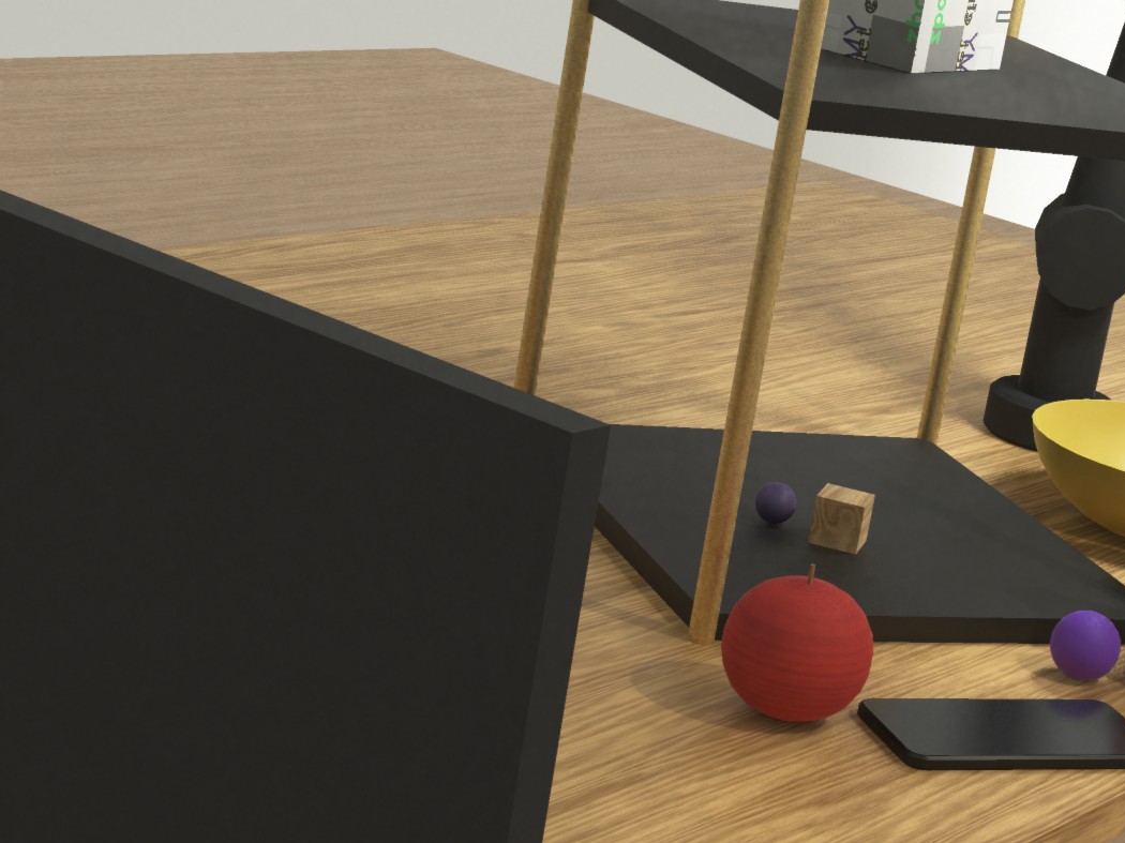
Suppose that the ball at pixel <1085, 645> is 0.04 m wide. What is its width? 0.04 m
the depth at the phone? roughly 1.44 m
